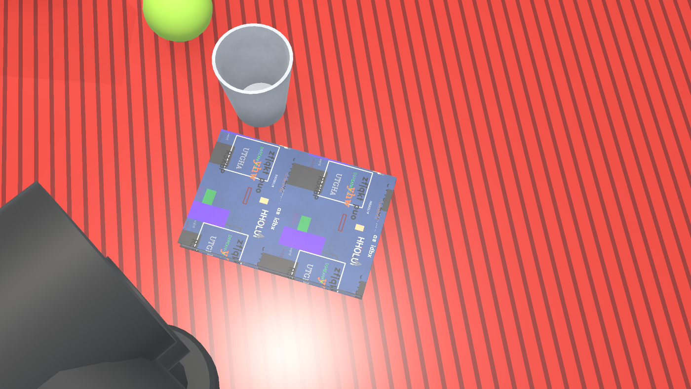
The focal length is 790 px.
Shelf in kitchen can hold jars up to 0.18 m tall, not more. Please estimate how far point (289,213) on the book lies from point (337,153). 0.081 m
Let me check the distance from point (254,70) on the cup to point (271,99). 0.07 m
